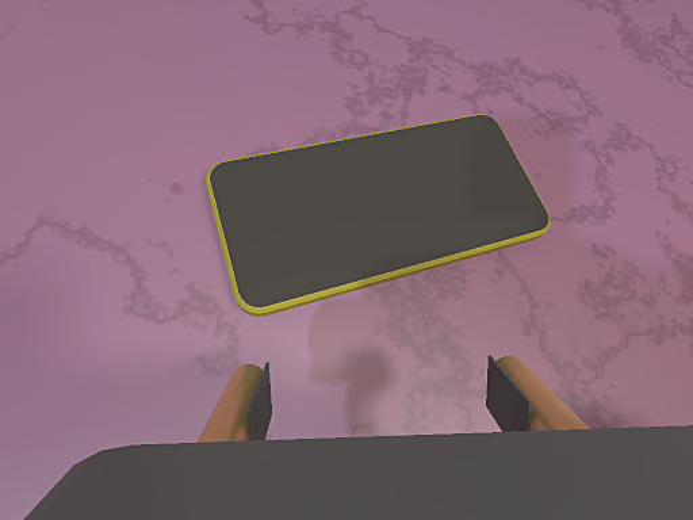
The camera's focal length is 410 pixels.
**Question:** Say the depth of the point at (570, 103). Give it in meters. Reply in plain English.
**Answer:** Its depth is about 0.244m.

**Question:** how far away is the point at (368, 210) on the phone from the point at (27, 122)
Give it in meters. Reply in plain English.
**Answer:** Roughly 0.161m.

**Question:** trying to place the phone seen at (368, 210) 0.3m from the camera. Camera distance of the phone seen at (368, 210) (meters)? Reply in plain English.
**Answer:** Its depth is about 0.187m.

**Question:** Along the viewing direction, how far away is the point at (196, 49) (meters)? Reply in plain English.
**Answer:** I'd say 0.219m.

